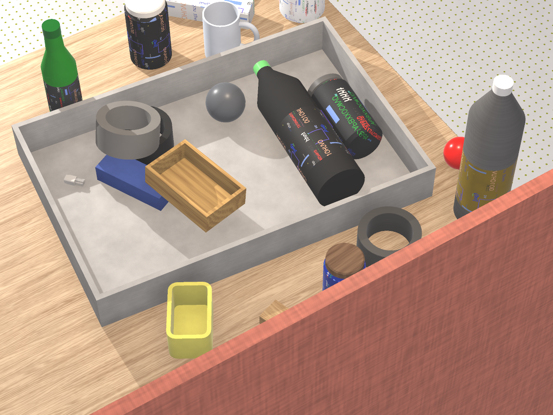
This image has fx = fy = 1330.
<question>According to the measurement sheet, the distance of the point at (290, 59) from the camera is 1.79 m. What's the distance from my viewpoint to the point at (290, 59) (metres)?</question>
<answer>1.79 m.</answer>
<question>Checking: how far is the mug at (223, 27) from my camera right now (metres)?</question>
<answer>1.73 m.</answer>
